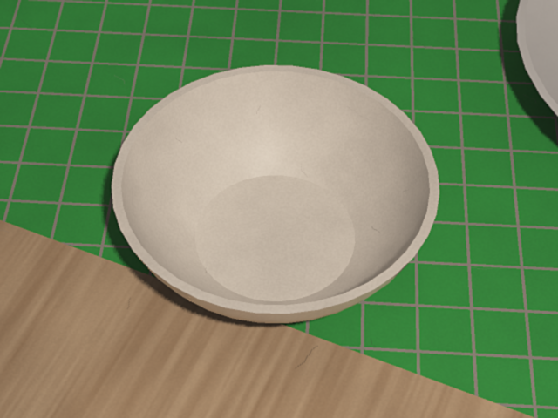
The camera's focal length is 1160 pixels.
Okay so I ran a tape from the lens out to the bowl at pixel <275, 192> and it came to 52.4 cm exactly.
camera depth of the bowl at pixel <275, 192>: 52.4 cm
